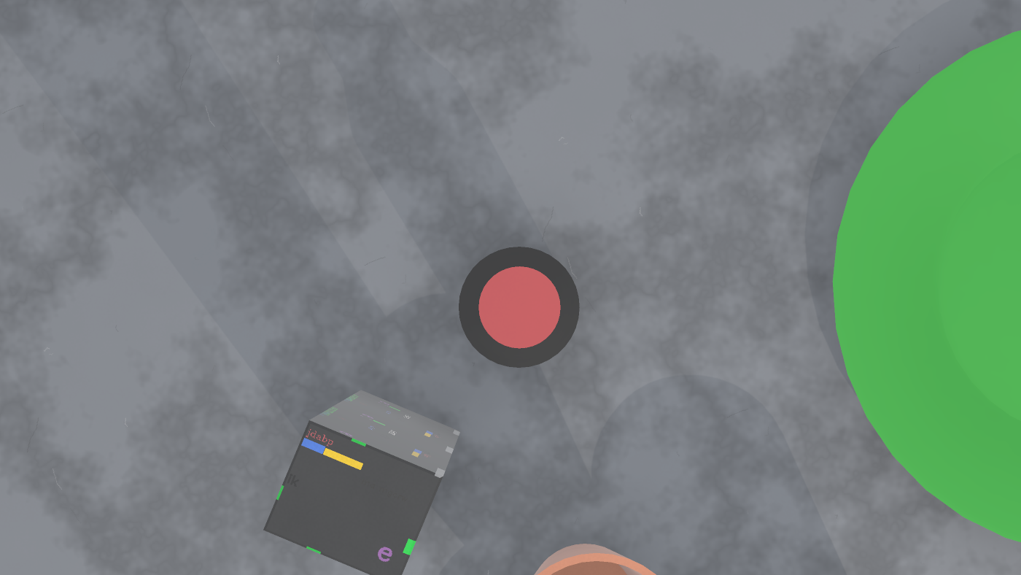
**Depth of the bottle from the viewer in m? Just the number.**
0.609

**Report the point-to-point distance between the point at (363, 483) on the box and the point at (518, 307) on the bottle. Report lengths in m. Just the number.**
0.11

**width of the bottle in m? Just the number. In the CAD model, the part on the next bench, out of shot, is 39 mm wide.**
0.046

